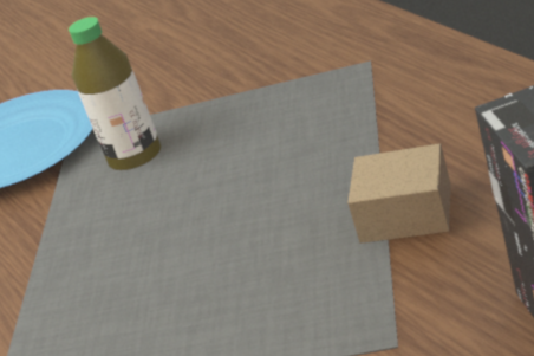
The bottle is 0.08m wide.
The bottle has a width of 0.08m.
